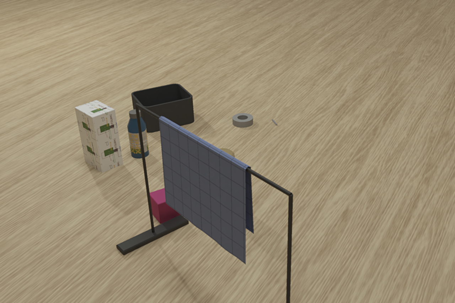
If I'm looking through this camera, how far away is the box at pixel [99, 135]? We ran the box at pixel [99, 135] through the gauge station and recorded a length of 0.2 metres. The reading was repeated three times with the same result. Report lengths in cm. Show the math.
True size ≈ 20.0 cm (your figure)
Edges: (93, 101), (106, 170)
Size in the image = √((106 - 93)² + (170 - 101)²) = 70 px
Focal length ≈ 520 px
Distance from the camera = focal length × true size / size in the image = 520 × 20.0 / 70 = 148.6 cm
